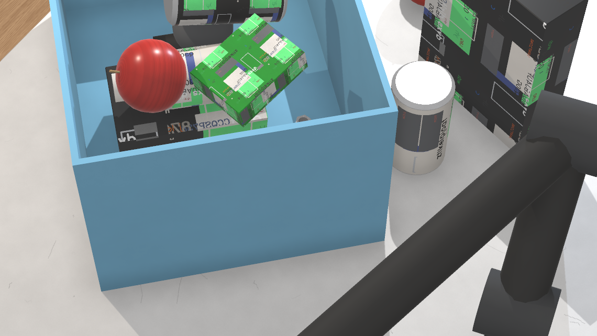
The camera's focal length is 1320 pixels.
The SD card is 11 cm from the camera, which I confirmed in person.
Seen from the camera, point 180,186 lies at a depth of 123.1 cm.
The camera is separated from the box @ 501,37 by 135.6 cm.
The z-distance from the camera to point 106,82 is 150.9 cm.
